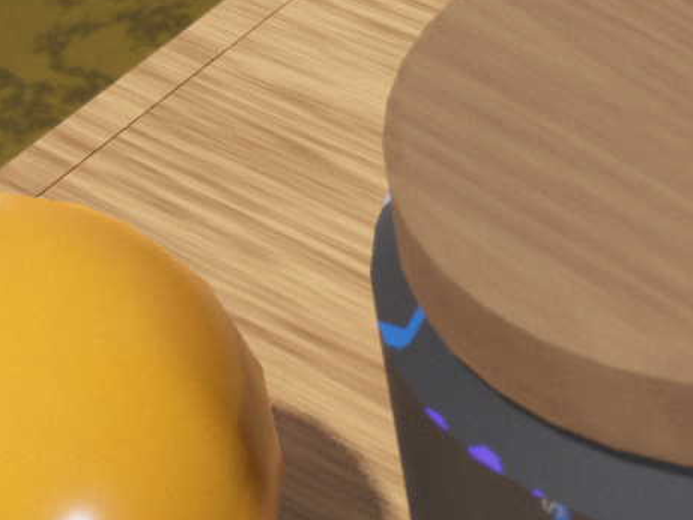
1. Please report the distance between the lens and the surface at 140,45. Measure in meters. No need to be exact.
2.39 m
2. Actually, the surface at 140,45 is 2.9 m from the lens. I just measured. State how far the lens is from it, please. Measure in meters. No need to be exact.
2.9 m
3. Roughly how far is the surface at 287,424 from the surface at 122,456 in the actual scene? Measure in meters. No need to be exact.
0.1 m
